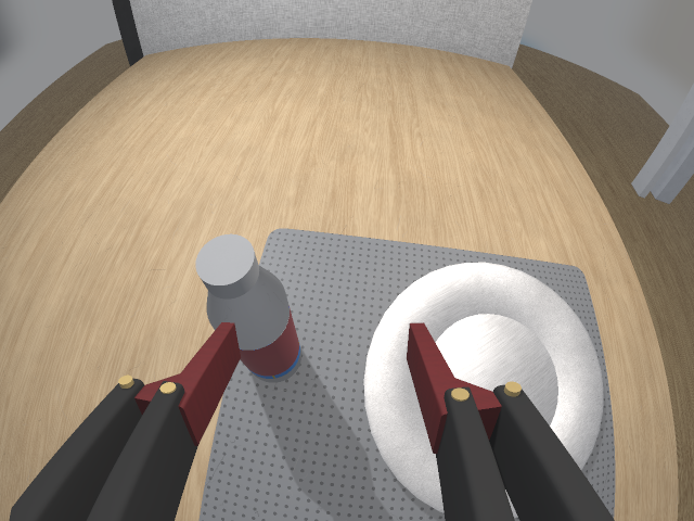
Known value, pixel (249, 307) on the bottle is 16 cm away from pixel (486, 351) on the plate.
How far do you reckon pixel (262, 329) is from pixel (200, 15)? 71.3 cm.
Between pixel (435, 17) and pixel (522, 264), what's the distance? 53.6 cm.
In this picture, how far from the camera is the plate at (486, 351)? 19.7 cm.
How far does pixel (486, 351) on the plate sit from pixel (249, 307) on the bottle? 16 cm.
